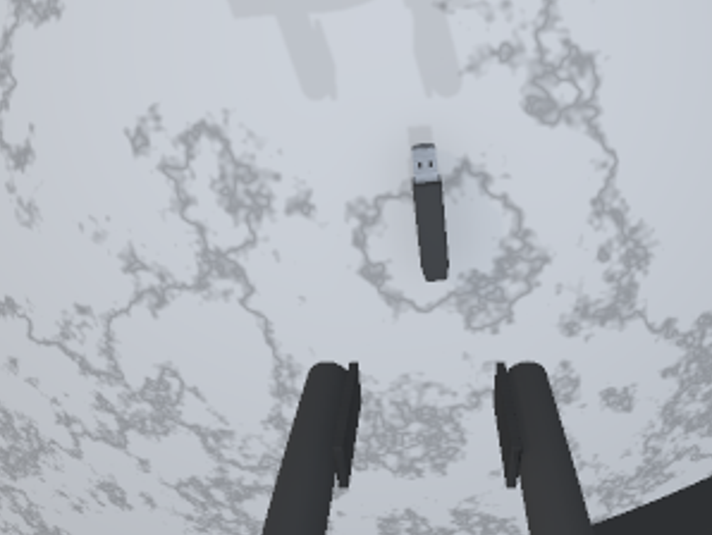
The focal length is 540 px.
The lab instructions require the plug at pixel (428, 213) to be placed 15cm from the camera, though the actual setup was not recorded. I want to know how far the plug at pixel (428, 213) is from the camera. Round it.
About 18cm

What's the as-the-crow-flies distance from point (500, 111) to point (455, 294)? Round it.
About 7cm

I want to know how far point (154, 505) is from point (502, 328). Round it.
About 23cm

